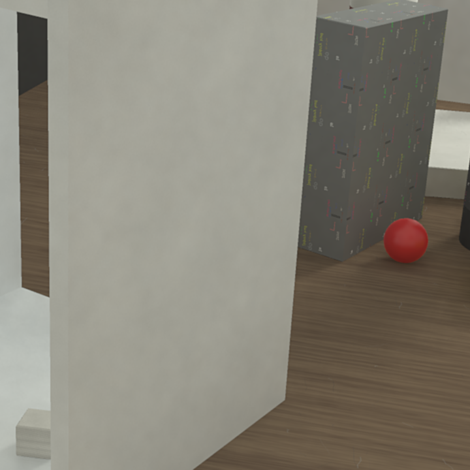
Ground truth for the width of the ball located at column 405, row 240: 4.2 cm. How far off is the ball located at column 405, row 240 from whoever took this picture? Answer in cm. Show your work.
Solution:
True size ≈ 4.2 cm (from the question)
Endpoints: (383, 240), (427, 240)
Apparent size = 427 - 383 = 44 px
Focal length ≈ 1120 px
Distance = focal length × true size / apparent size = 1120 × 4.2 / 44 = 106.9 cm
